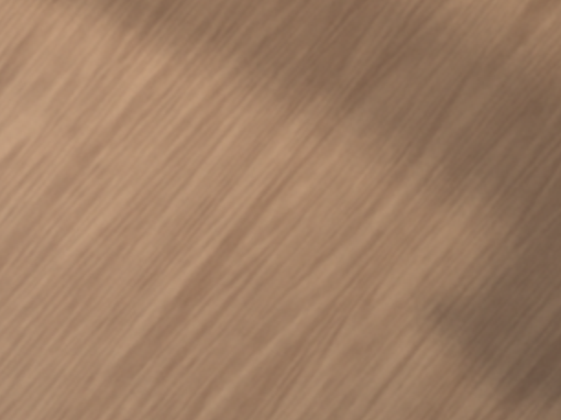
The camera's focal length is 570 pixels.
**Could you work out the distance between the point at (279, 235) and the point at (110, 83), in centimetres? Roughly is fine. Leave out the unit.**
16

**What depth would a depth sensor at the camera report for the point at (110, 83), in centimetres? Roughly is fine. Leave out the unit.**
37

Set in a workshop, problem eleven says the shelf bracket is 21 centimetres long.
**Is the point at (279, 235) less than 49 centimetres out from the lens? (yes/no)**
Yes

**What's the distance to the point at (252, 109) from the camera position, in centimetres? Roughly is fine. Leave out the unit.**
39

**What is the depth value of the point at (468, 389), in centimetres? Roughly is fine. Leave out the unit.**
44

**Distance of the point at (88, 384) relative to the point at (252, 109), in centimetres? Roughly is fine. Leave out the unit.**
22

